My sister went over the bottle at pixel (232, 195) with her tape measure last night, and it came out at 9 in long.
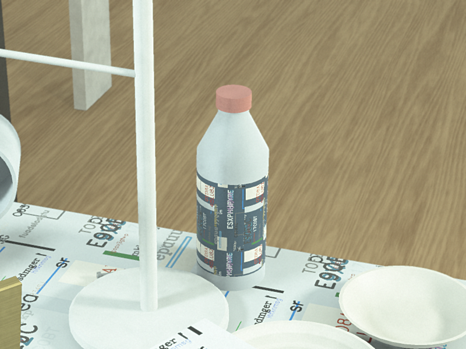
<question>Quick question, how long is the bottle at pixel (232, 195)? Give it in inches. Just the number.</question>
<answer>9</answer>
